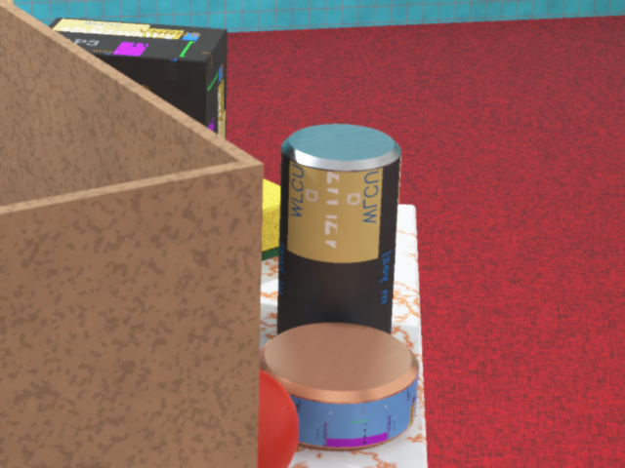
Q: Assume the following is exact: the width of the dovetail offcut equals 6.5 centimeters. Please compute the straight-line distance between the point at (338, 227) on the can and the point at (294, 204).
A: roughly 2.8 centimeters
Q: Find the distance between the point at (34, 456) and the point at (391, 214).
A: roughly 35.5 centimeters
